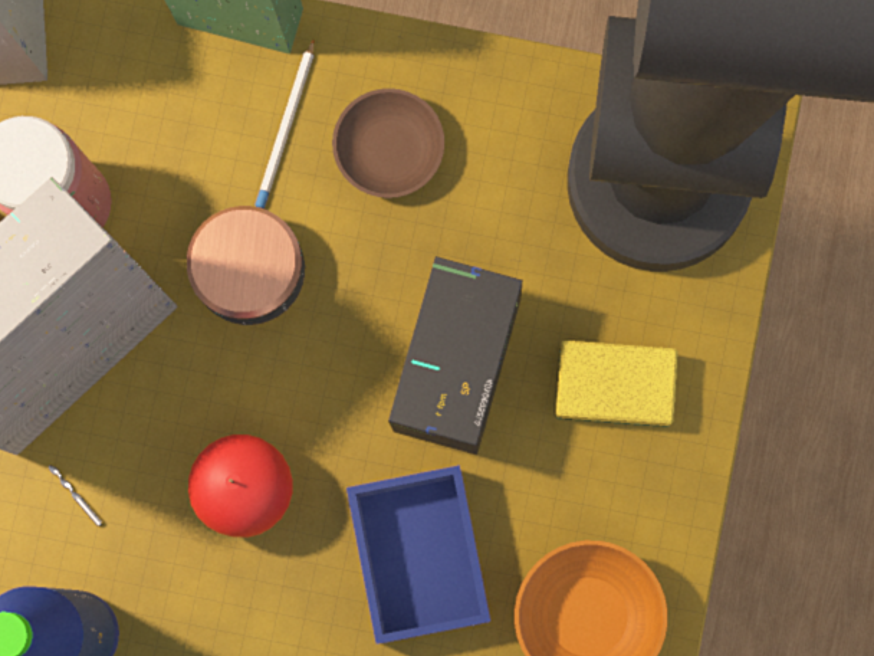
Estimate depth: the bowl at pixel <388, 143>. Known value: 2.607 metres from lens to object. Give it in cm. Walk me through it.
Distance = 260.7 cm (from the question)
No estimate is needed, so the answer is 260.7 cm.
